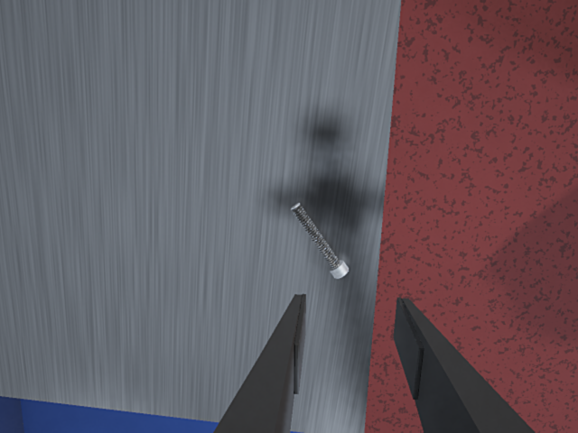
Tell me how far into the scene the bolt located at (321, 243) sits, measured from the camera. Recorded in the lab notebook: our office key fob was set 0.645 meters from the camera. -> The bolt located at (321, 243) is at a depth of 0.168 meters.
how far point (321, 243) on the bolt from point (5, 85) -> As the crow flies, point (321, 243) on the bolt to point (5, 85) is 0.177 meters.
